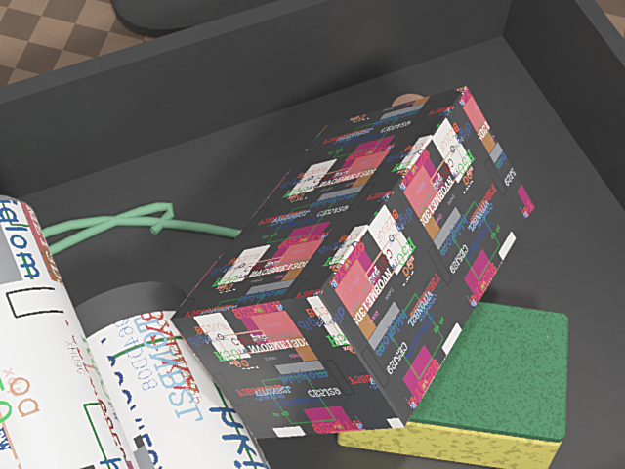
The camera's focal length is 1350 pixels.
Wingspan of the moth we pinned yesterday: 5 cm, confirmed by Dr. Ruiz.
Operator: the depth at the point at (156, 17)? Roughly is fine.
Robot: Looks like 70 cm.
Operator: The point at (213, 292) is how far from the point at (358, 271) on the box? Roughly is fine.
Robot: 6 cm
